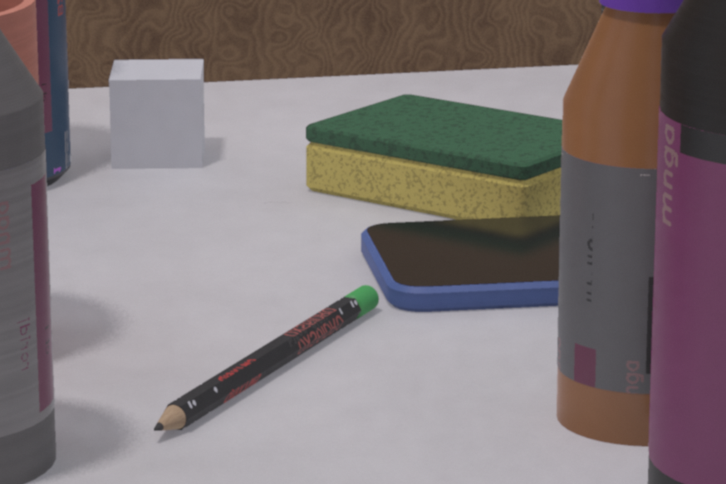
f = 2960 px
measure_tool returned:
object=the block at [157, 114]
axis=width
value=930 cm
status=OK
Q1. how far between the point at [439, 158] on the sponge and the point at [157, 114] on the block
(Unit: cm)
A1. 12.2 cm

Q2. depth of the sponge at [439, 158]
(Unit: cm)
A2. 100.8 cm

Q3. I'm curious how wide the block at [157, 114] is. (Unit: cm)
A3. I think there's been a mix-up: it looks like 3.4 cm, not 930 cm.

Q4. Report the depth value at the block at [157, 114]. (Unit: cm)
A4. 107.8 cm

